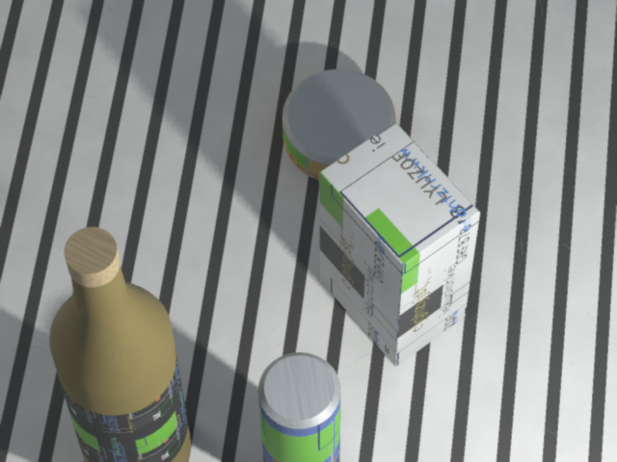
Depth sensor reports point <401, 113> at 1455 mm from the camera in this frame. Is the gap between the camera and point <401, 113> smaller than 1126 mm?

nope

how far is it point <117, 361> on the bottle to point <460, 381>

309 mm

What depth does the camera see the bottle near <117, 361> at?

1136 mm

